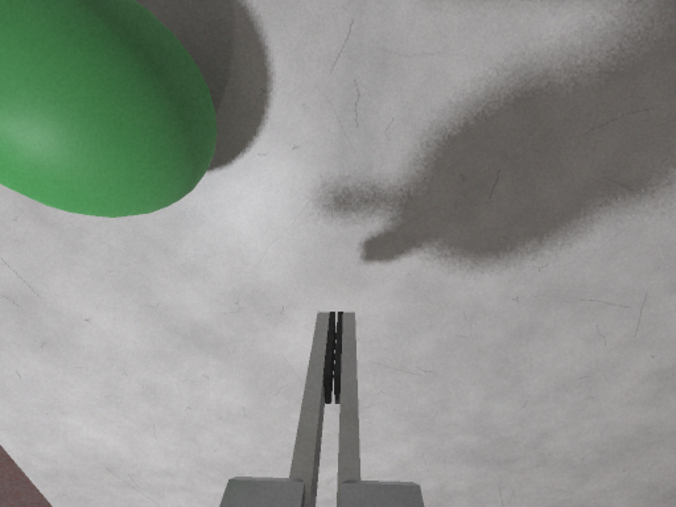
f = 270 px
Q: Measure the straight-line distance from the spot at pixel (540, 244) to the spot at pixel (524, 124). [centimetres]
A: Around 6.3 cm.
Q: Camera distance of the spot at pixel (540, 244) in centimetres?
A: Around 14.4 cm.
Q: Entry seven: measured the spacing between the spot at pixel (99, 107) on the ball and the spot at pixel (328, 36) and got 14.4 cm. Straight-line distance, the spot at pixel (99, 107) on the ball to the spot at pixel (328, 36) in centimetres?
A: 14.4 cm.
